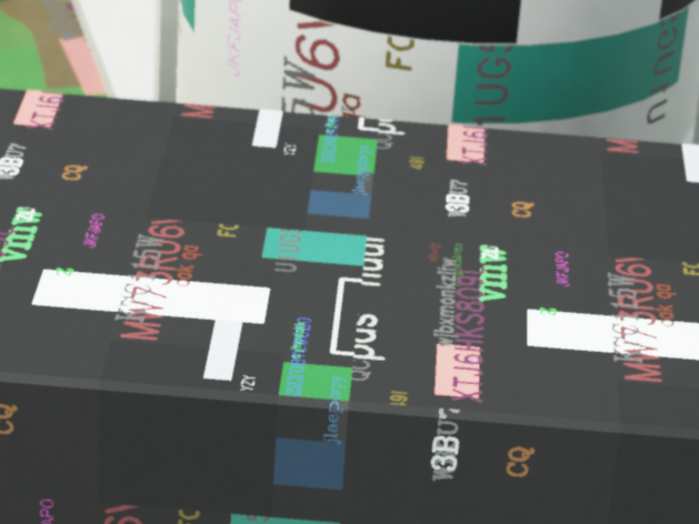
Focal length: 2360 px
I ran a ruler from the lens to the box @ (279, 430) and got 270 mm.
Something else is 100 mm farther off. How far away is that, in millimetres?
370 mm
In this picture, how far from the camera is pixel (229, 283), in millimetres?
290 mm
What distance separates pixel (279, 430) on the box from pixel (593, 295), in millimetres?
47 mm
